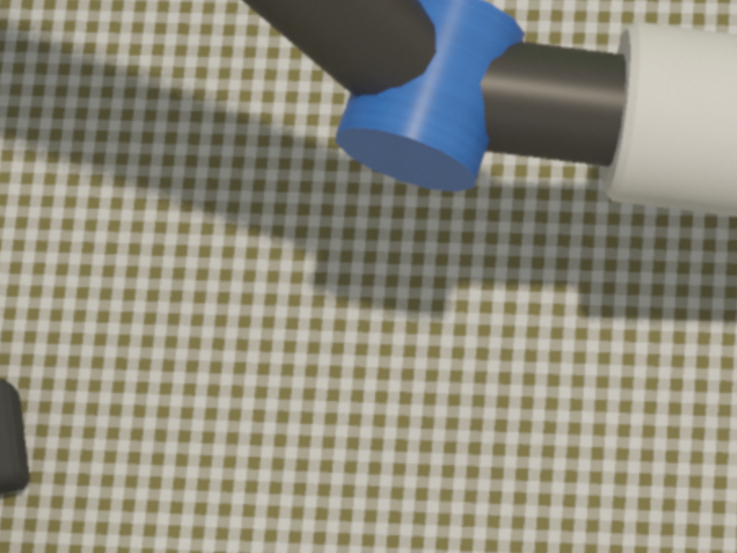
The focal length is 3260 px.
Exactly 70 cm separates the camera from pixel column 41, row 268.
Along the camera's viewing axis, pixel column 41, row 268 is 70 cm out.
